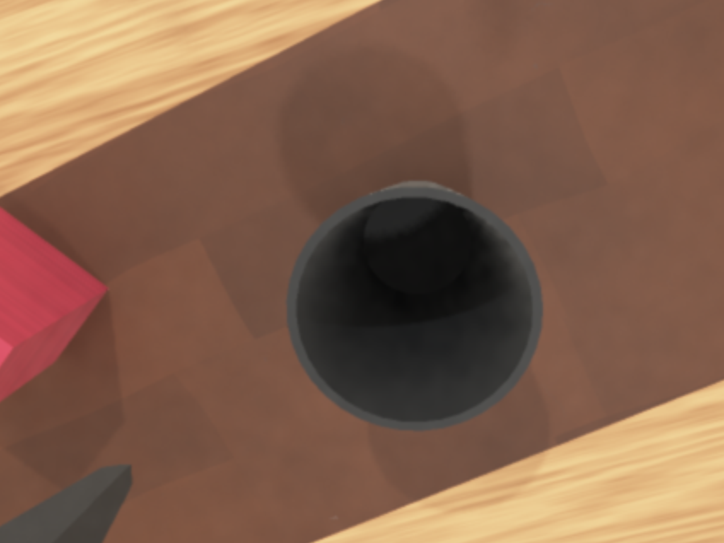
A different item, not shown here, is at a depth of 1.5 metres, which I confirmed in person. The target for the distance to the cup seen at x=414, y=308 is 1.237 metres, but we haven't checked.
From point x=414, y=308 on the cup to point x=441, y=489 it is 0.101 metres.
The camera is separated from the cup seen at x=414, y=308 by 0.288 metres.
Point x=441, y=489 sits 0.331 metres from the camera.
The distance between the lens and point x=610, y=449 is 0.319 metres.
